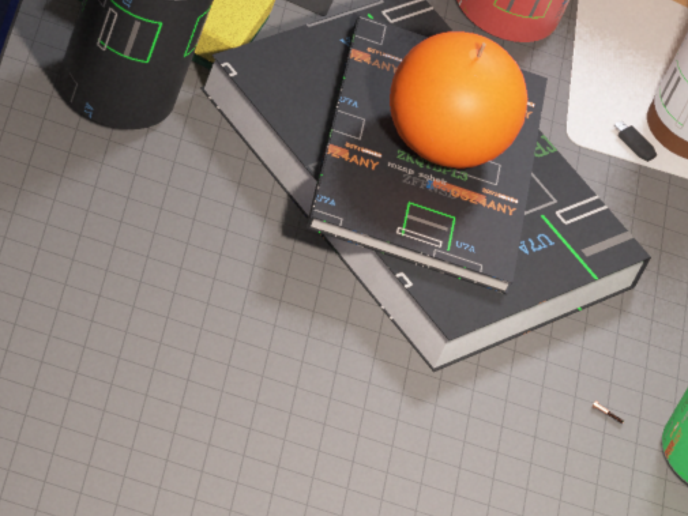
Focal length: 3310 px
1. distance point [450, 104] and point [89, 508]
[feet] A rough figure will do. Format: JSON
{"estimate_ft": 1}
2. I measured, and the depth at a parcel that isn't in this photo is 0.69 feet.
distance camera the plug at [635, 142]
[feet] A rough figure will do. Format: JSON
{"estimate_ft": 7}
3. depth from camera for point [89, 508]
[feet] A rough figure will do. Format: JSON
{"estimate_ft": 6}
